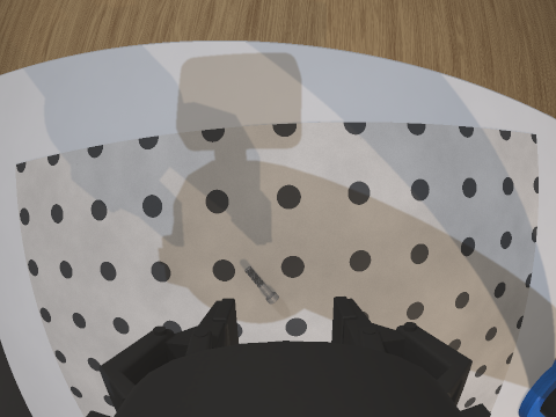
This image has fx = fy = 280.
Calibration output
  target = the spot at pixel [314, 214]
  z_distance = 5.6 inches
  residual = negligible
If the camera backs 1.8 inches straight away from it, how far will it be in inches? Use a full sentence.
It works out to 7.4 inches.
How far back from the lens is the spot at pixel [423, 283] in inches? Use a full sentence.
The spot at pixel [423, 283] sits 5.8 inches from the camera.
